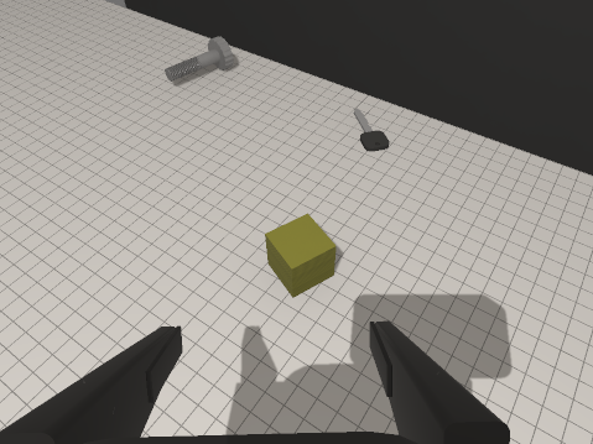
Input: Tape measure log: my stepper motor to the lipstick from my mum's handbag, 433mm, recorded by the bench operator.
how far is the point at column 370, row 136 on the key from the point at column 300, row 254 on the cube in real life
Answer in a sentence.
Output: From the point at column 300, row 254 on the cube to the point at column 370, row 136 on the key it is 148mm.
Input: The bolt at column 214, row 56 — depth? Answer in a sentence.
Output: The scene depth at the bolt at column 214, row 56 is 415mm.
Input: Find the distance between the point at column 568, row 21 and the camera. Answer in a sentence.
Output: The point at column 568, row 21 is at a depth of 555mm.
